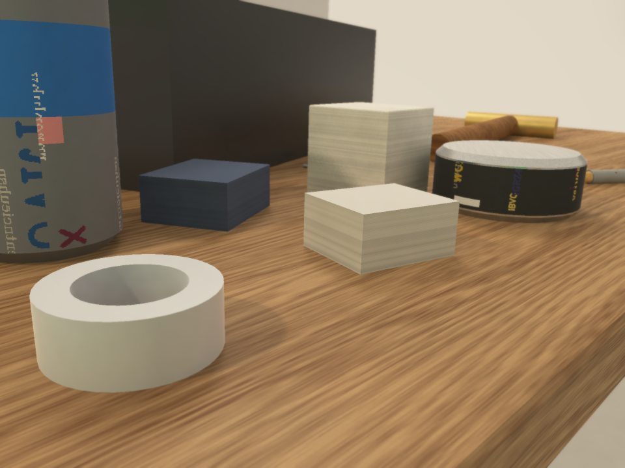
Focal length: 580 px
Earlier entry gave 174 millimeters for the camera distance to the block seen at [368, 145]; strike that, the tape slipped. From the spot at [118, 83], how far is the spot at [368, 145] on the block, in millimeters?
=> about 156 millimeters
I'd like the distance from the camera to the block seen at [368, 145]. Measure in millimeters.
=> about 332 millimeters
